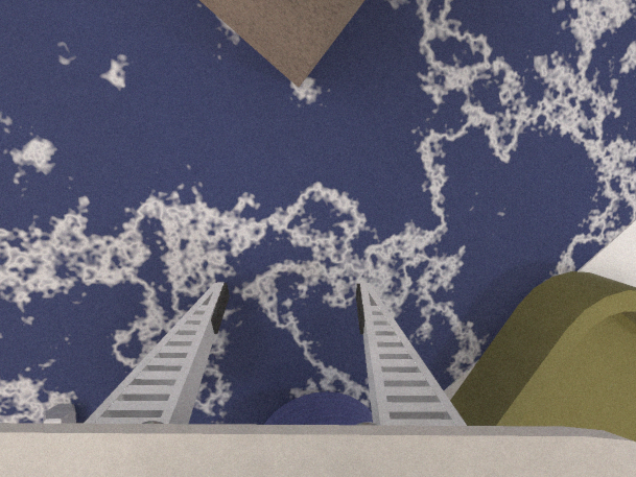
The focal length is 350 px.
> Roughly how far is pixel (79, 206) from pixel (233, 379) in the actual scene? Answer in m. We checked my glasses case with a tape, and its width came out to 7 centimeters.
0.078 m
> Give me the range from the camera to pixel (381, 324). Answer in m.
0.1 m
